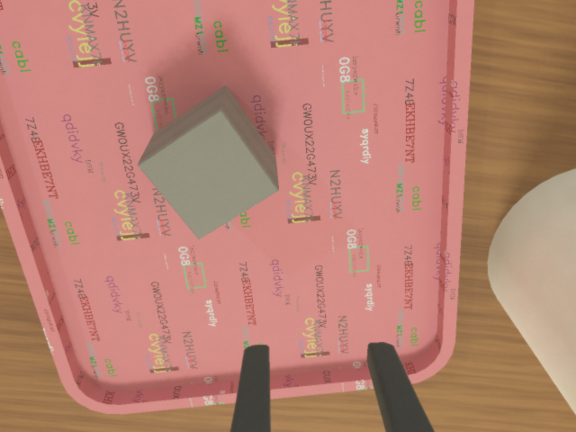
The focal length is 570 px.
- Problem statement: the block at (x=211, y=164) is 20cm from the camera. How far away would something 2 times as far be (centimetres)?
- 40cm
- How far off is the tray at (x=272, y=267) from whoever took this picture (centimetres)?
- 26.2cm
